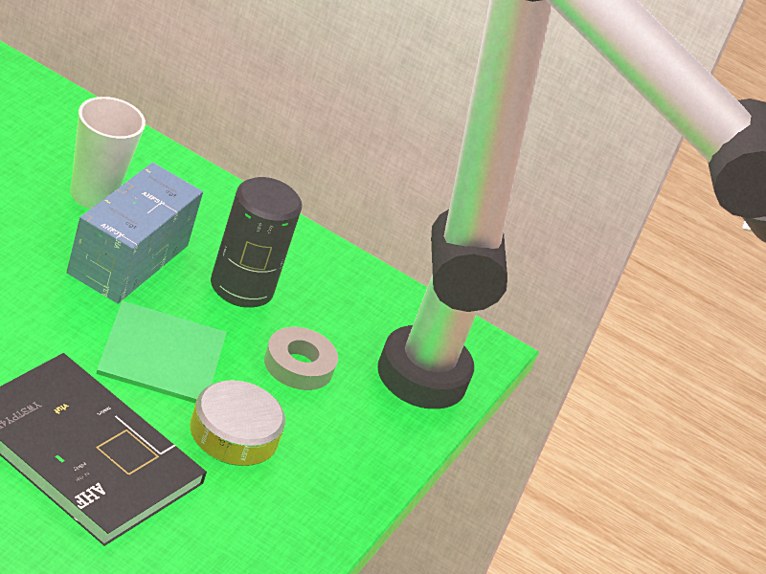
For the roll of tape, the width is 0.07 meters.
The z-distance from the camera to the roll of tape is 2.08 meters.
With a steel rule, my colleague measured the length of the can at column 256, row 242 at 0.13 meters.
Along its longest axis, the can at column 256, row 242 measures 0.13 meters.
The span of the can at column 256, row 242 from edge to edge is 0.06 meters.
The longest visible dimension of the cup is 0.1 meters.
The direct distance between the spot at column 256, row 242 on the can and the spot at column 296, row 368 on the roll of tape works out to 0.13 meters.
